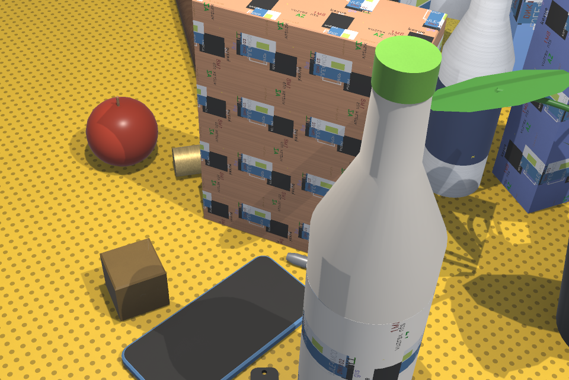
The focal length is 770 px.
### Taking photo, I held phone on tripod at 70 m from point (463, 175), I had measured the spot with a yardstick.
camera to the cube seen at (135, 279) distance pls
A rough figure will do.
Depth: 58 cm.

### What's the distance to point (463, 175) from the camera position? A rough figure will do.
Roughly 70 cm. The 70 m figure must have the wrong number or unit.

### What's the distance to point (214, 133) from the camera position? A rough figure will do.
It's 61 cm away.

